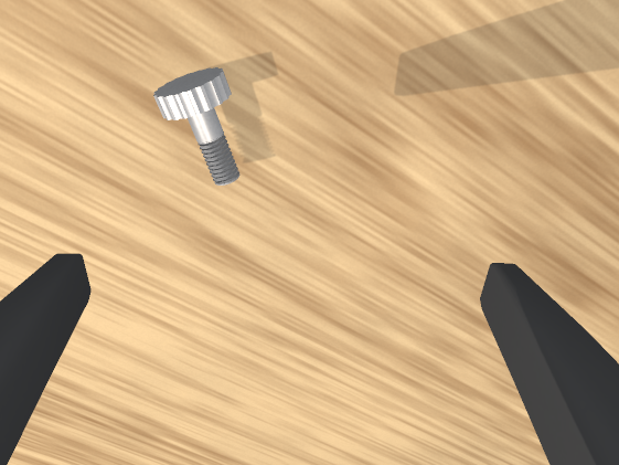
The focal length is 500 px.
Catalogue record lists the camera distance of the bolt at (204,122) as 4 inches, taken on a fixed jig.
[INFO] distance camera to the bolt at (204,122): 4 inches
